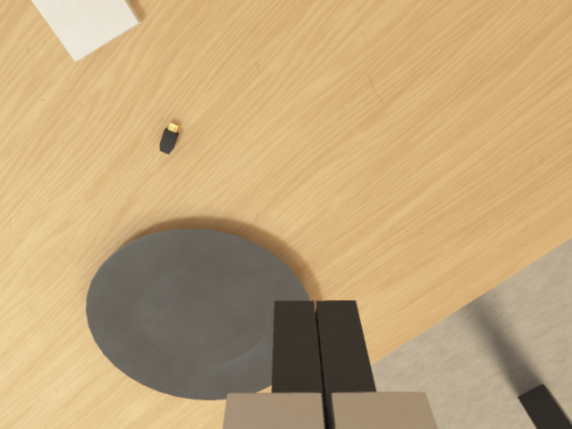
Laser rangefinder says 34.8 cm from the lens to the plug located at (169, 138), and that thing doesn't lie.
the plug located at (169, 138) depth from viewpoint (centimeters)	34.8
